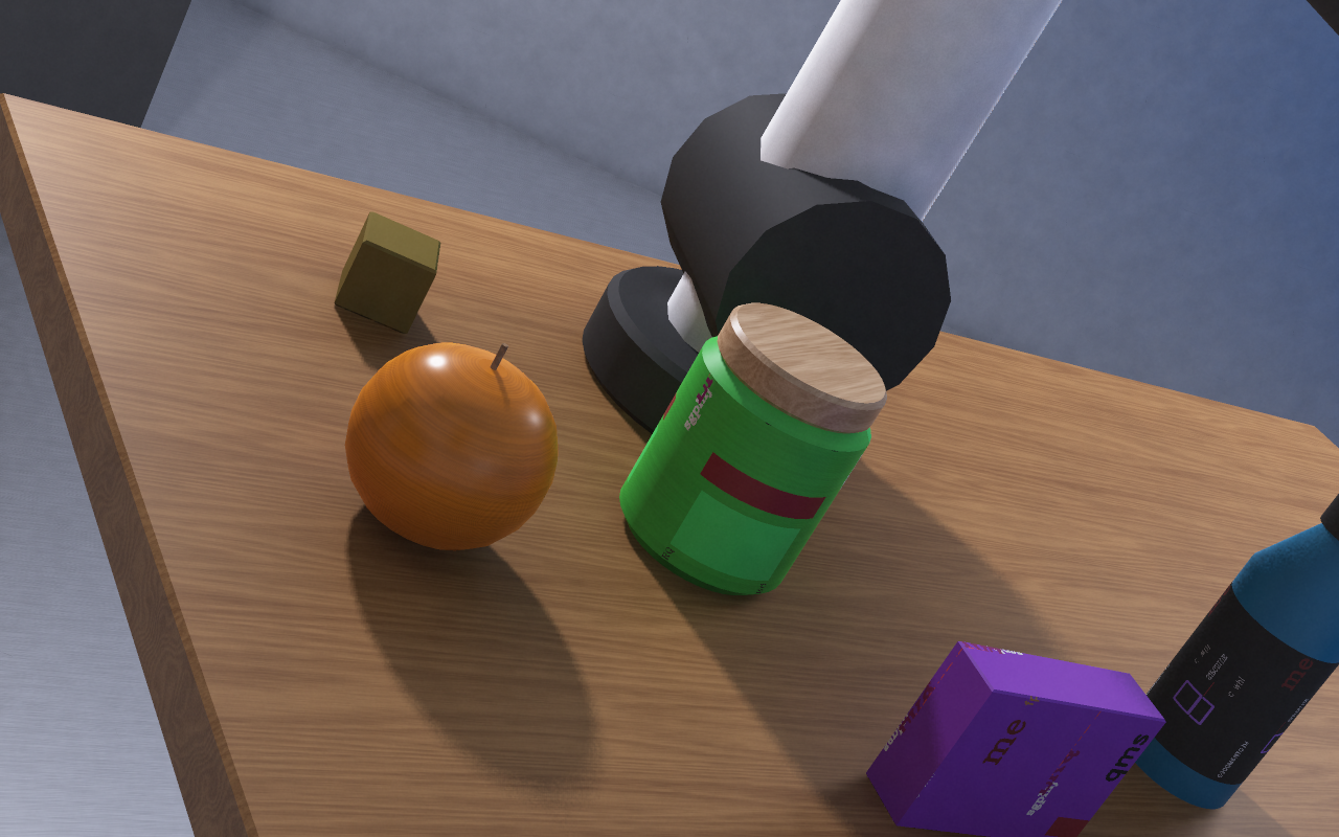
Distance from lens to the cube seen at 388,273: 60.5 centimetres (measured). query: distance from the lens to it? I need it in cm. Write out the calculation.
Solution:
Depth = 60.5 cm, as given
So the depth is 60.5 cm.
